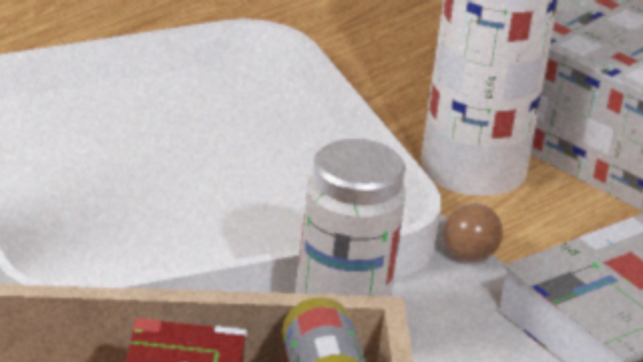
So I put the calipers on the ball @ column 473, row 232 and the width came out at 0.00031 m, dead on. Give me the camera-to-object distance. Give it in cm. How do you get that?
0.00031 m can't be right, so I'll go by the picture.
Real size ≈ 3.7 cm
Edge pixels: (445, 232), (501, 232)
Apparent size = 501 - 445 = 56 px
Focal length ≈ 2320 px
Distance from the camera = focal length · real size / apparent size = 2320 · 3.7 / 56 = 153.3 cm
